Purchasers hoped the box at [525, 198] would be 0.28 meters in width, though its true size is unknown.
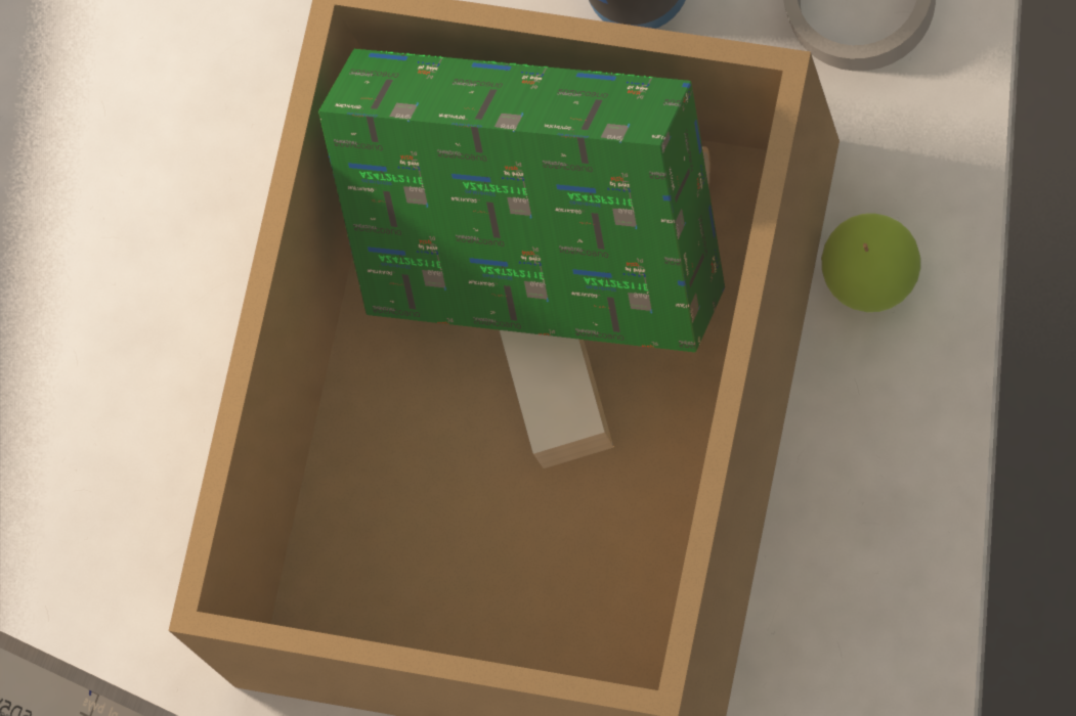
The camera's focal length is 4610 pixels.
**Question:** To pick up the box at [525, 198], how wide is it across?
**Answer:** Around 0.22 meters.

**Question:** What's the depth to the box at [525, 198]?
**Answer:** Around 2.68 meters.

